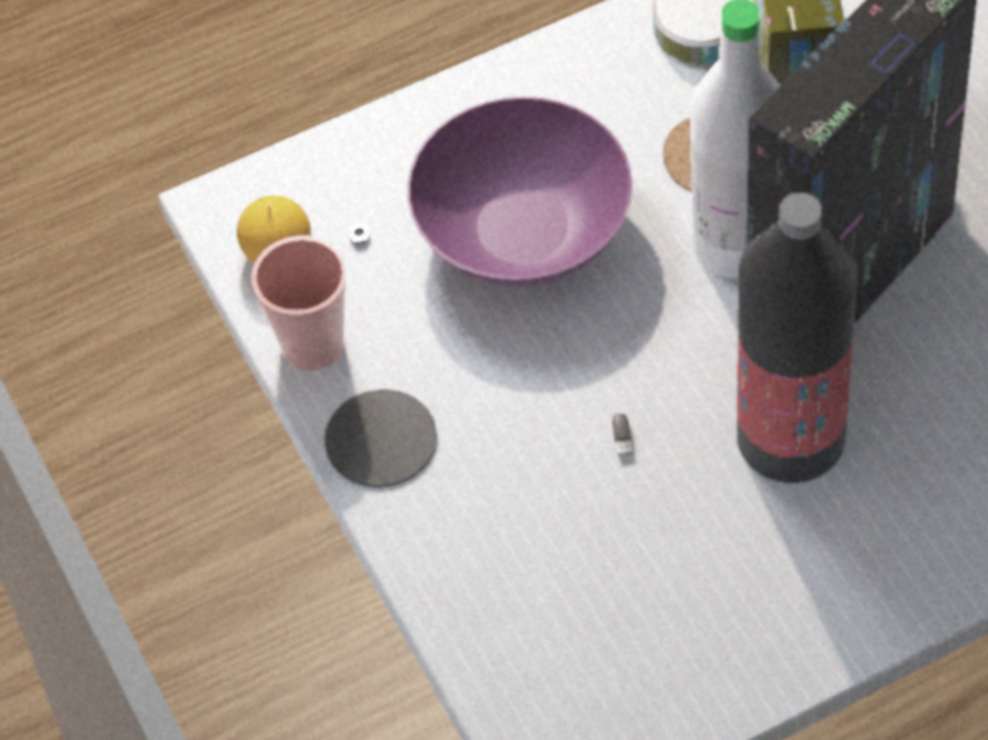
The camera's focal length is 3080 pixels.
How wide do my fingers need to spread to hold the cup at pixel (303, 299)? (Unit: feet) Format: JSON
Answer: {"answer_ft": 0.2}
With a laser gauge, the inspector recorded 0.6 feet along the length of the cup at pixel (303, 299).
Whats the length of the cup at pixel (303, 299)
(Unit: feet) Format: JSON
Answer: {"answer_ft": 0.6}
